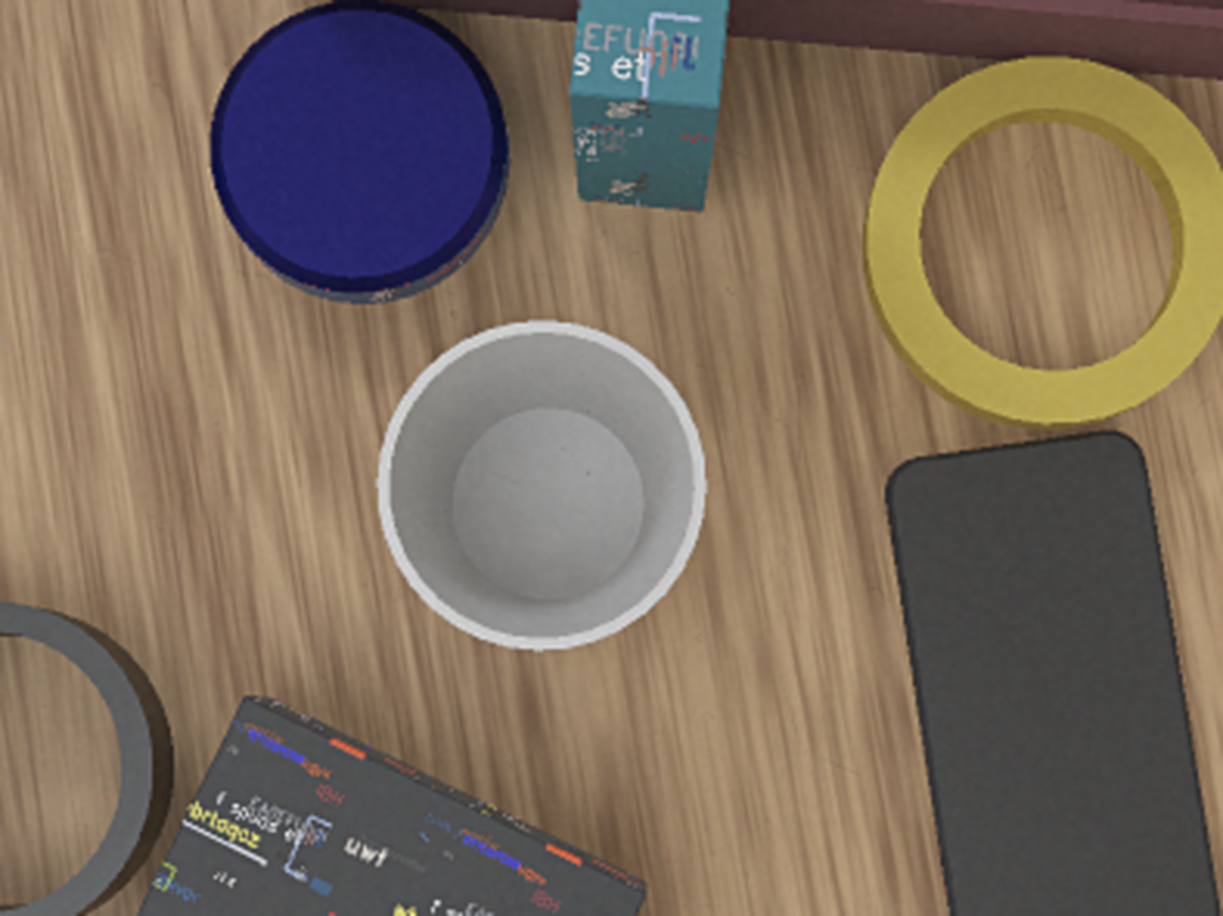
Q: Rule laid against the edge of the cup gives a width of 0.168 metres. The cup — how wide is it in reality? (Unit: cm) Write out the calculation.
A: Physical span = 16.8 cm, as given
No estimate is needed, so the answer is 16.8 cm.
